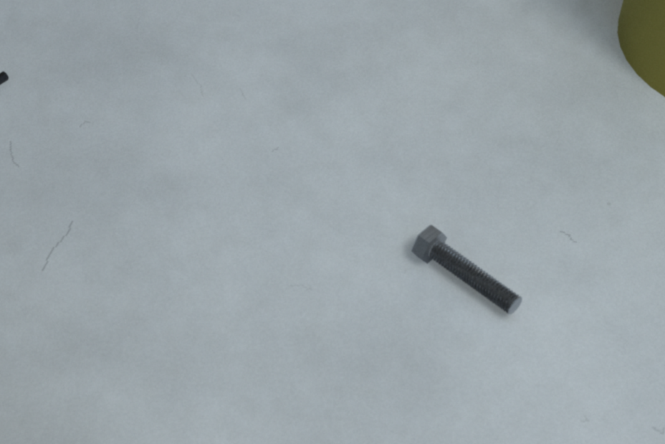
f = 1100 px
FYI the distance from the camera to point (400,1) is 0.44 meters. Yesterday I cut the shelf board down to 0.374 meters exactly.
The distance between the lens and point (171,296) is 0.347 meters.
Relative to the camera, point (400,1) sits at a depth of 0.44 meters.
